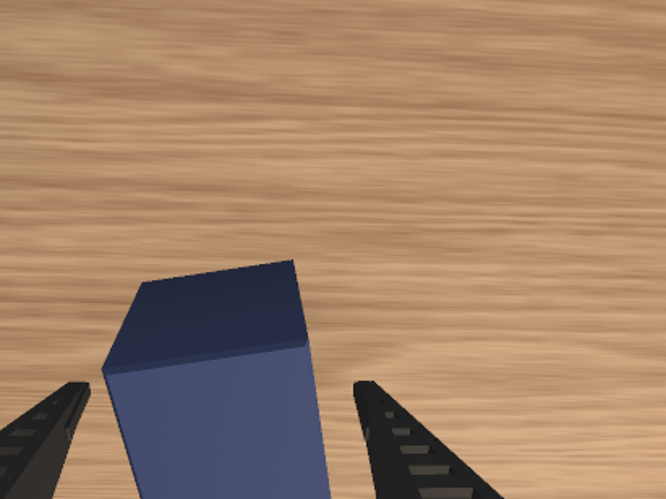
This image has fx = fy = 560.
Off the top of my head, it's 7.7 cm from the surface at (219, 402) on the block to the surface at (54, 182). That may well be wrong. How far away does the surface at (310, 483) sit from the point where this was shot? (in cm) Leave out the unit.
14.7
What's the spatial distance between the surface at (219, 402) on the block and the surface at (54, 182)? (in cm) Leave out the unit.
8.9
